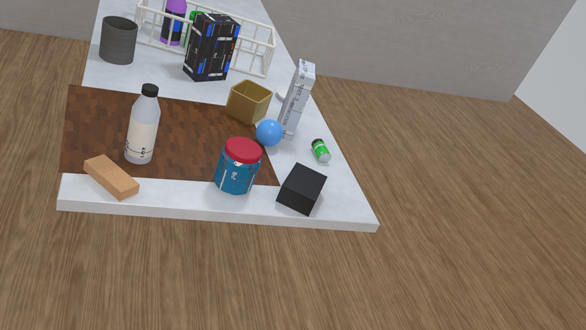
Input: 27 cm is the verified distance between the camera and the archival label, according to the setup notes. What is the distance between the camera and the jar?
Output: 88.7 cm
